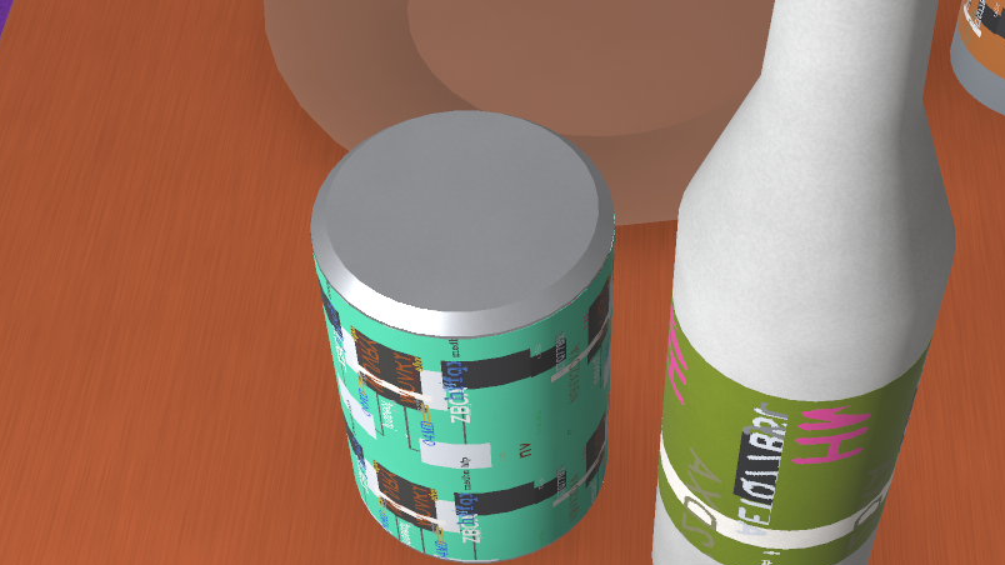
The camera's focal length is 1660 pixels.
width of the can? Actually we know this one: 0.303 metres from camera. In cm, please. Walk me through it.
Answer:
Depth = 30.3 cm (from the question)
Endpoints: (329, 337), (610, 337)
Size in pixels = 610 - 329 = 281 px
Actual size = depth * size in pixels / focal length = 30.3 * 281 / 1660 = 5.1 cm
